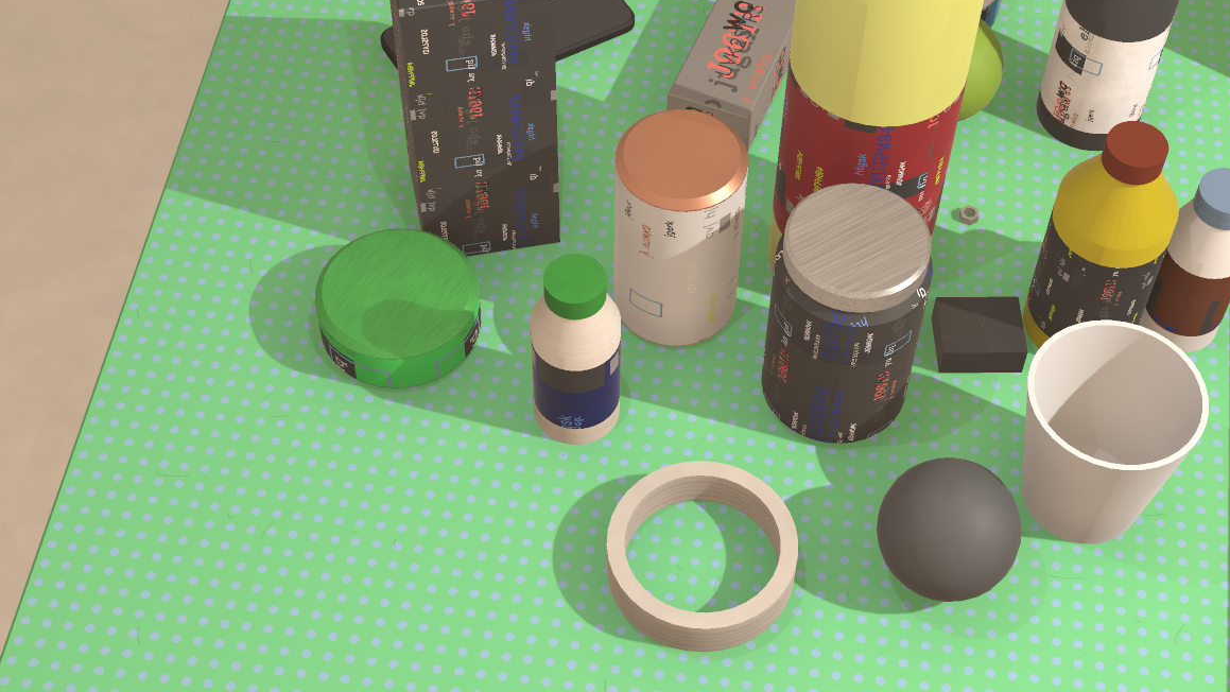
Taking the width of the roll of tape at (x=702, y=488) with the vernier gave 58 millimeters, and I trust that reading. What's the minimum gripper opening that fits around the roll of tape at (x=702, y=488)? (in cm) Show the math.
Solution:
Actual size ≈ 5.8 cm, as given
No estimate is needed, so the answer is 5.8 cm.
